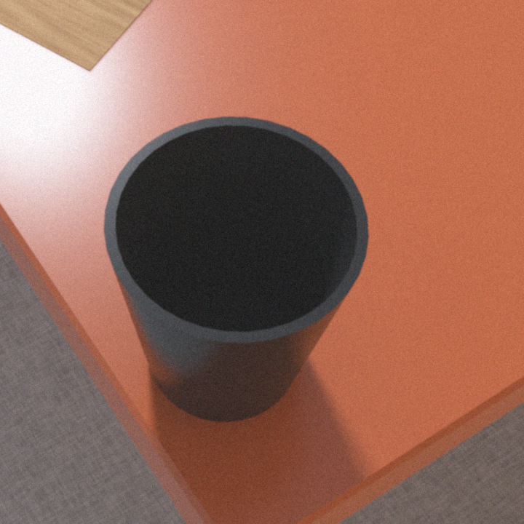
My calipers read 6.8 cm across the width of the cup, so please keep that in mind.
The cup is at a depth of 36.9 cm.
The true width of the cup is 6.8 cm.
